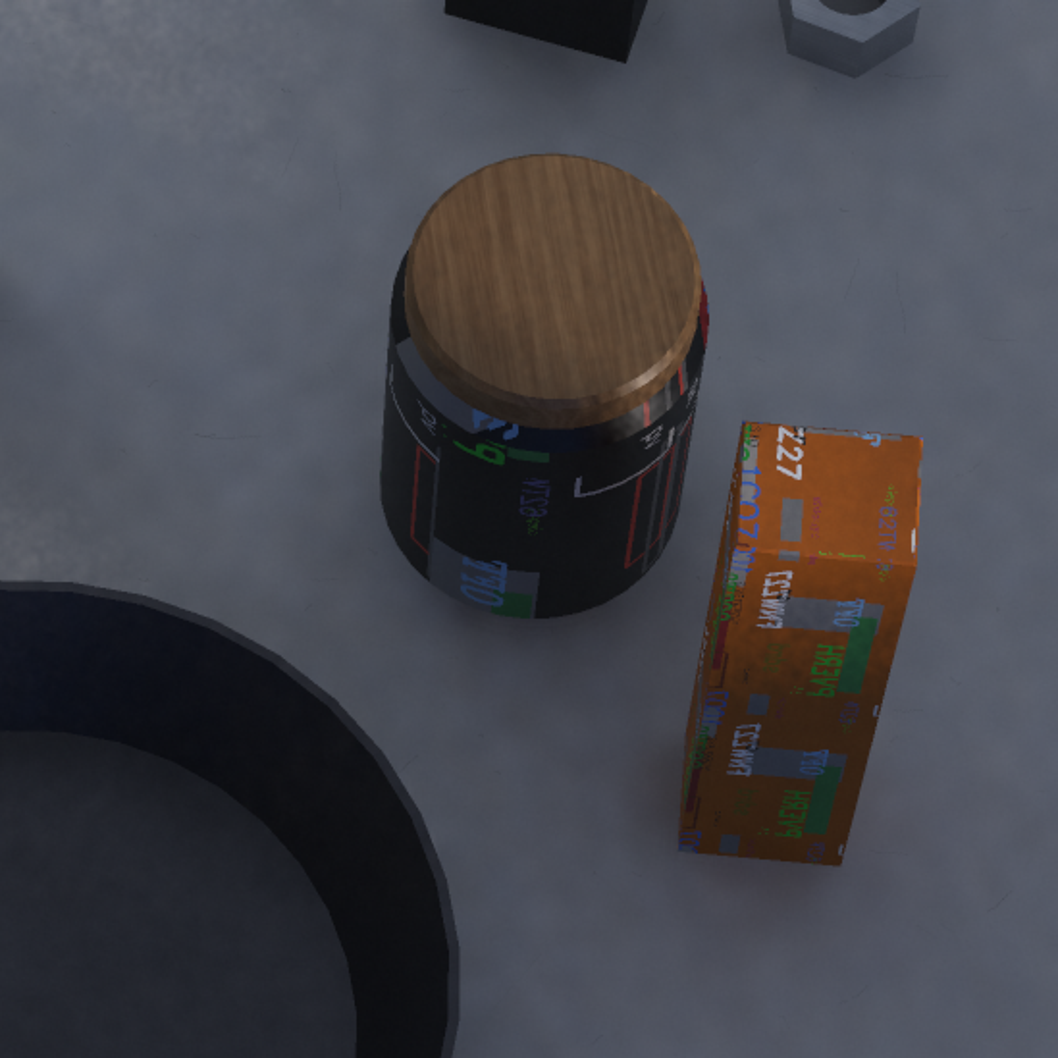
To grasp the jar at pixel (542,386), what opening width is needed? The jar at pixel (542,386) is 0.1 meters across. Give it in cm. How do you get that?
True size ≈ 10.0 cm (given)
Answer: 10.0 cm
